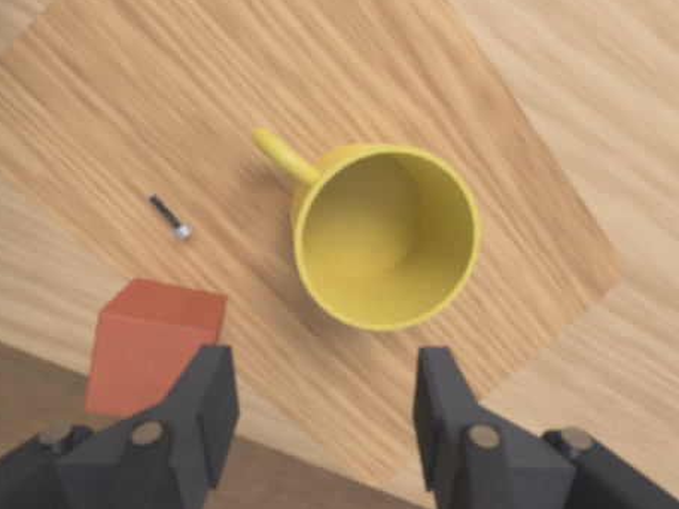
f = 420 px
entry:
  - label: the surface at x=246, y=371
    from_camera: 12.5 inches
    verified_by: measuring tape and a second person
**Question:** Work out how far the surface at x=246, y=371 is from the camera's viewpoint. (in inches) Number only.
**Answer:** 12.5

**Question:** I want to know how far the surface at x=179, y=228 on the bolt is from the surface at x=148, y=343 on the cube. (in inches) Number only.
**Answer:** 3

